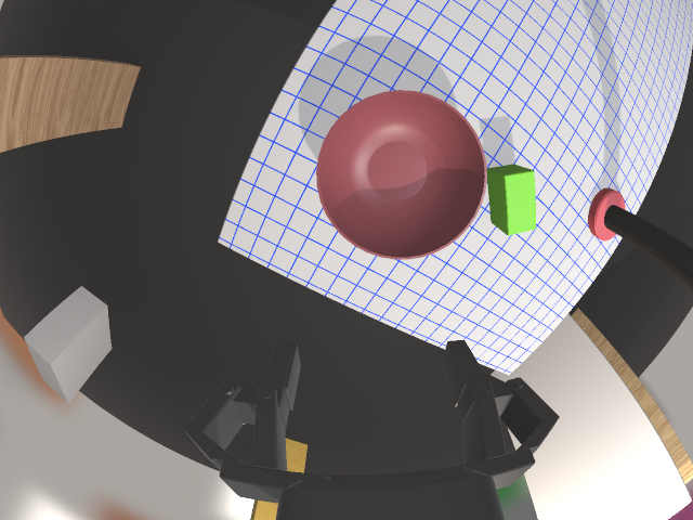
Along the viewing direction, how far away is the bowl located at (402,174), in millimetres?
331 millimeters
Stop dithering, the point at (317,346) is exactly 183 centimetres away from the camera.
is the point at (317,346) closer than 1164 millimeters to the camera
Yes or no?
no
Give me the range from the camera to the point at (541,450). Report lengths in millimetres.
1160 millimeters
